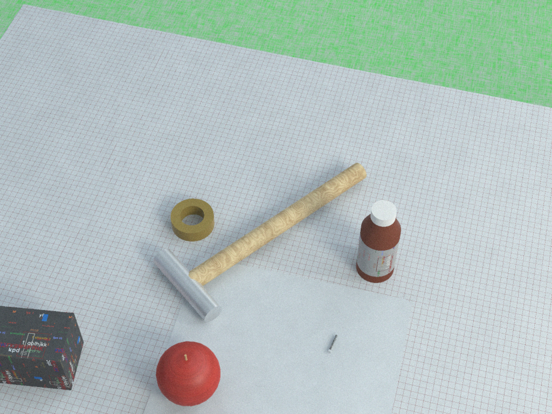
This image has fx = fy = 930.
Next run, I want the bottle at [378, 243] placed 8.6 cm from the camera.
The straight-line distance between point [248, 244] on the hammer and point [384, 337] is 20.8 cm.
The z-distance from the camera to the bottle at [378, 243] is 112.4 cm.
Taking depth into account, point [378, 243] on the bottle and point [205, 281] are 22.4 cm apart.
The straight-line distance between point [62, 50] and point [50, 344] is 56.3 cm.
